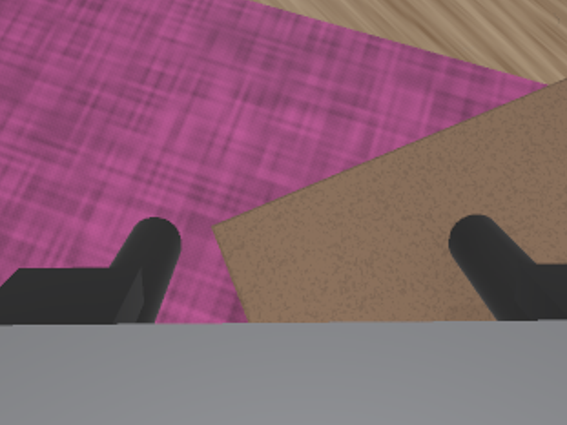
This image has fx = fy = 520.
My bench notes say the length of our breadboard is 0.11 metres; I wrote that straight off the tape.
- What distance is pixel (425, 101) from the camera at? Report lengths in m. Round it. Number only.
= 0.26
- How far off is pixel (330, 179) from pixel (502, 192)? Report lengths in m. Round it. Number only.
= 0.05
